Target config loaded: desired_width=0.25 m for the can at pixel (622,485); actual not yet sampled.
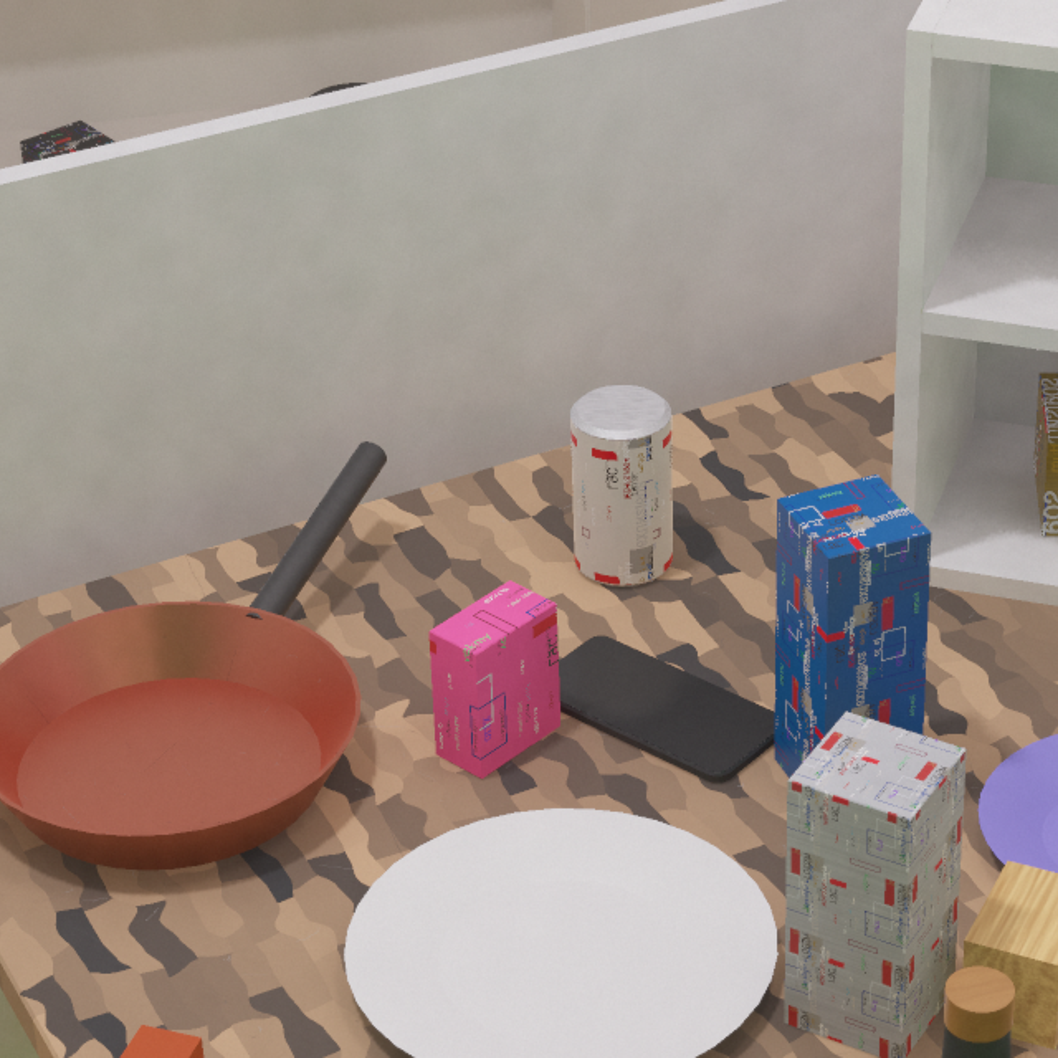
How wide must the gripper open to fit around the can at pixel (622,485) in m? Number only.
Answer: 0.06
